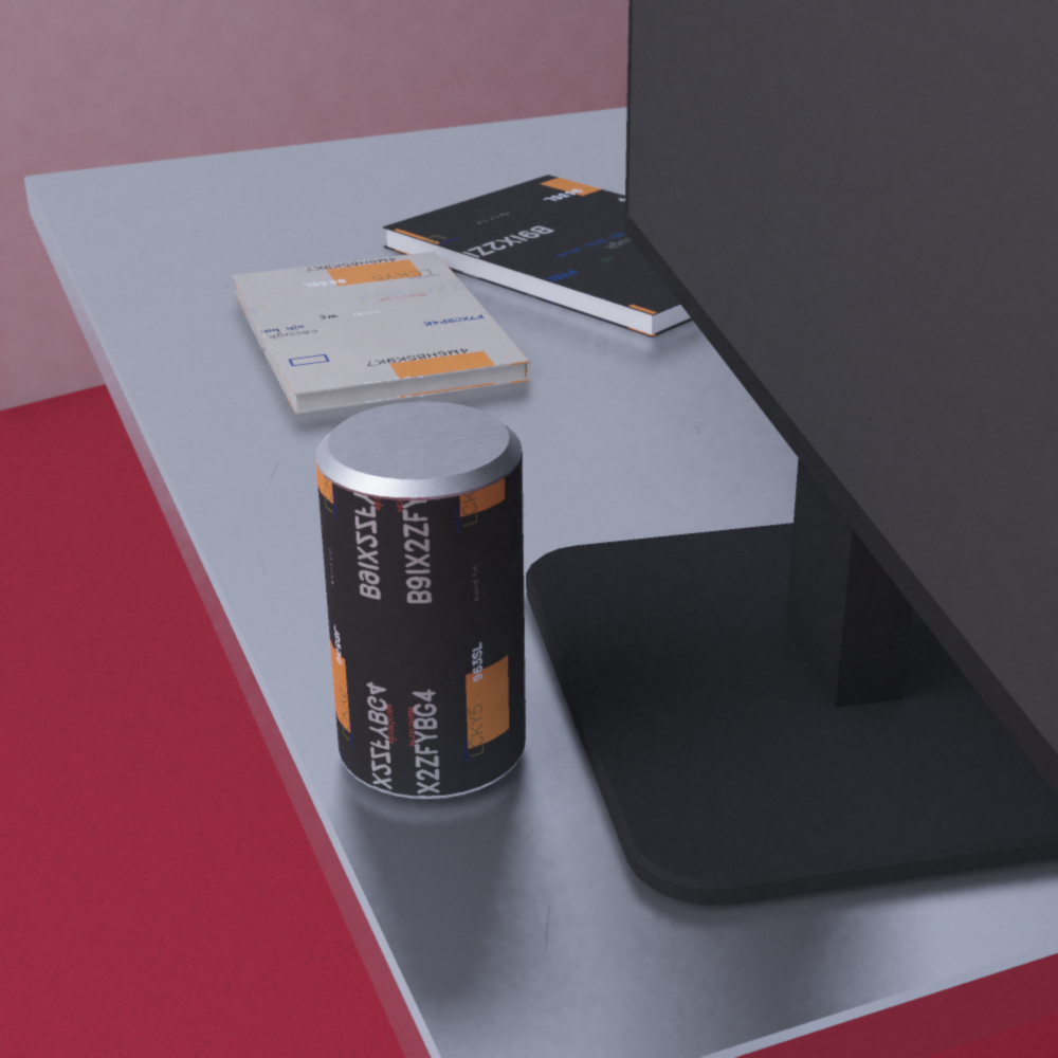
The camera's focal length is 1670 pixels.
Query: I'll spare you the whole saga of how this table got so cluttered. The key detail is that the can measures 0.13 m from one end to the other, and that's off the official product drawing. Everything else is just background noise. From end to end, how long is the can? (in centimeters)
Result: 13
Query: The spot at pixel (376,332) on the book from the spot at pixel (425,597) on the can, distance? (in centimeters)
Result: 40.1
